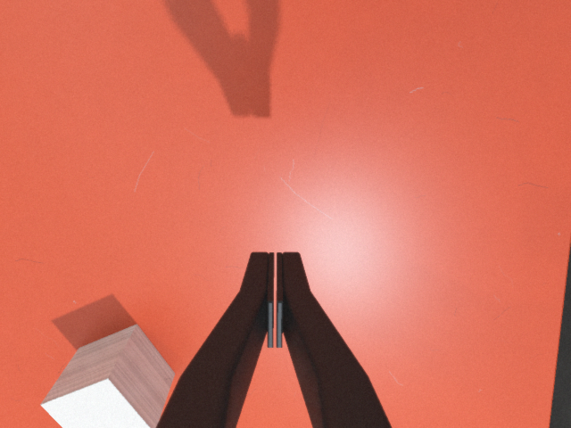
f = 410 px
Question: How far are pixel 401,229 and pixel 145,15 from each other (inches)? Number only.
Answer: 6.5

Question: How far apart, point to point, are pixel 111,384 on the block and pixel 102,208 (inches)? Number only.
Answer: 3.7

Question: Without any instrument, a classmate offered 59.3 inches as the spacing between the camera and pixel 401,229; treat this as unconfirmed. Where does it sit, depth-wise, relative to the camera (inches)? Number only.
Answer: 8.9

